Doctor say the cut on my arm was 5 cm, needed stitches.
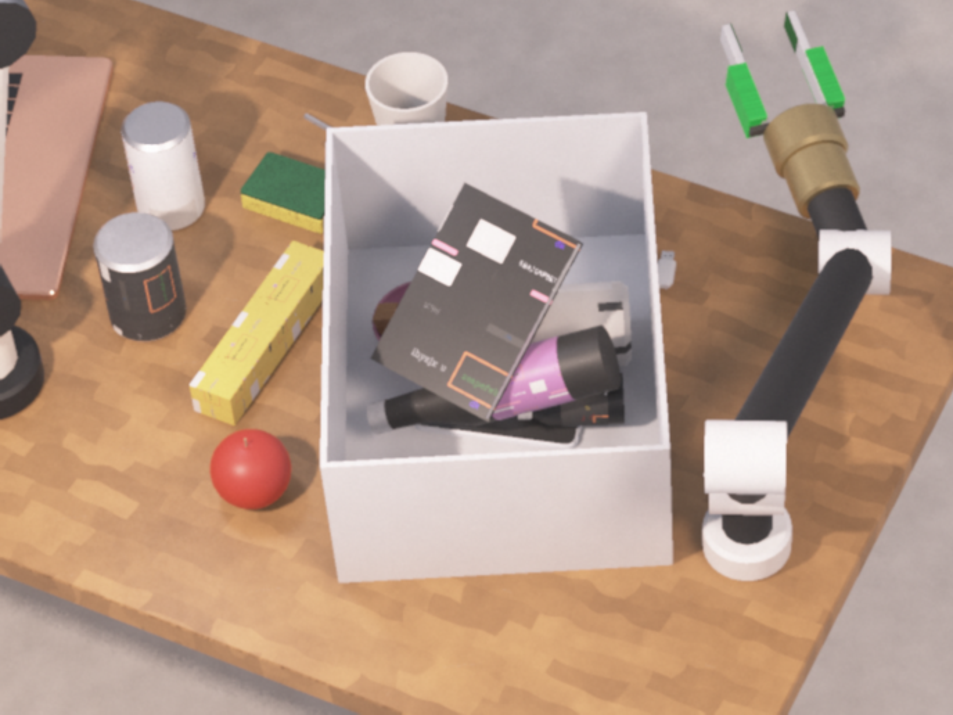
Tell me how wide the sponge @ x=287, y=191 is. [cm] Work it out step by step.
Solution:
Depth ≈ 320.3 cm
Edge pixels: (250, 177), (325, 202)
Size in pixels = √((325 − 250)² + (202 − 177)²) = 79 px
Focal length ≈ 3260 px
Real size = depth × size in pixels / focal length = 320.3 × 79 / 3260 = 7.8 cm
